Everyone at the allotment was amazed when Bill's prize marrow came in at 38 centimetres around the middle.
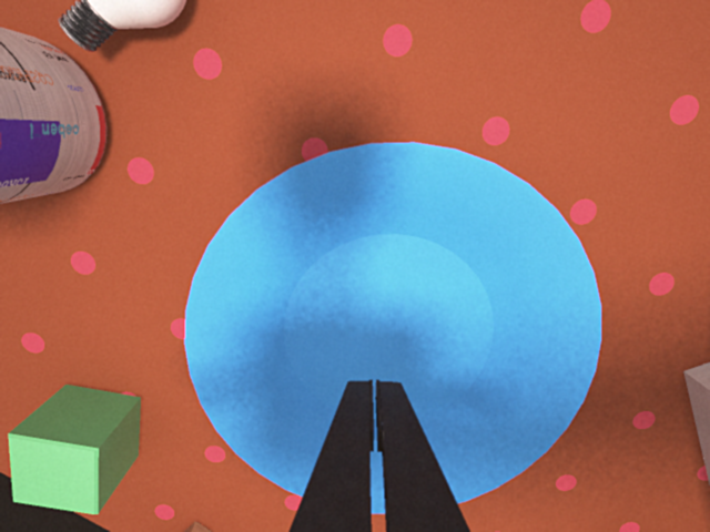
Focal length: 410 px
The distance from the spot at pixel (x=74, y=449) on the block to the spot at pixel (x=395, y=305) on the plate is 13.4 centimetres.
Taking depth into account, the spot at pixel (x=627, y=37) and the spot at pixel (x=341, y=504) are 16.8 centimetres apart.
